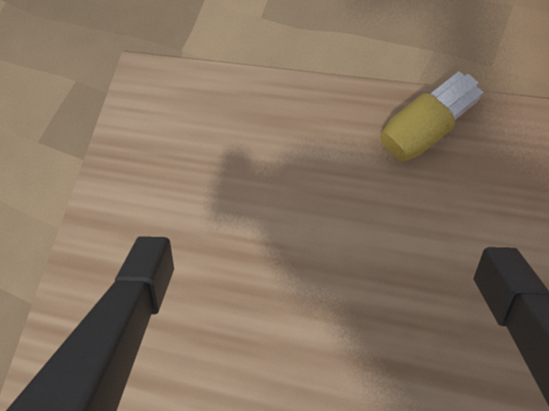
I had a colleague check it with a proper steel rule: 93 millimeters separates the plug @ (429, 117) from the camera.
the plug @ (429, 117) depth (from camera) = 93 millimeters
